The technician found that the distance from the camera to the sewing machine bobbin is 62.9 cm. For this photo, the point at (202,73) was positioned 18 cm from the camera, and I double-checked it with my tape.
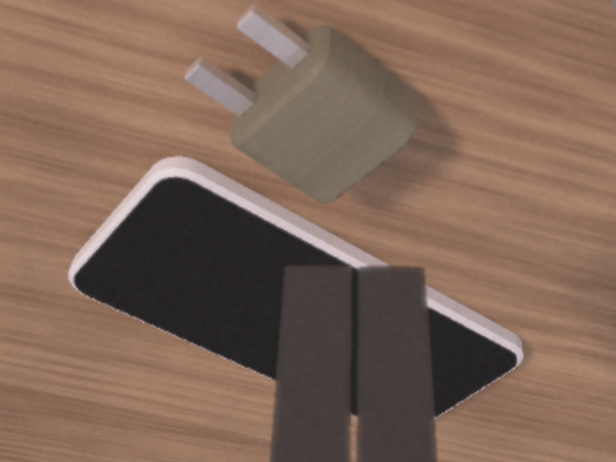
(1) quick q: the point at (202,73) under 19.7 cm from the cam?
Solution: Yes.
